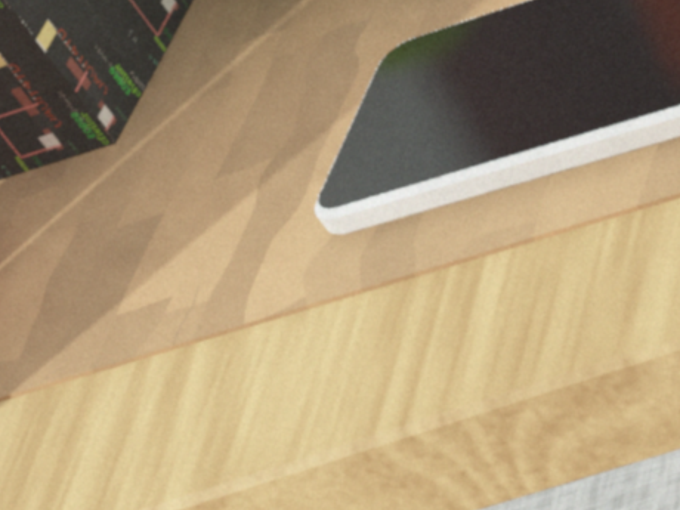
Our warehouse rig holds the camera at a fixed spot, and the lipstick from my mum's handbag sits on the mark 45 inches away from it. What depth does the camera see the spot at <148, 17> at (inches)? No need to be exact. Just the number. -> 38
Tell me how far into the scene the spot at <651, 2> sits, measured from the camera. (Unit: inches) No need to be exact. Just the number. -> 32
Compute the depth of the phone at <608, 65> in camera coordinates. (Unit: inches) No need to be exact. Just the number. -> 31
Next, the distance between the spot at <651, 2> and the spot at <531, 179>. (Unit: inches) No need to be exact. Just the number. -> 2
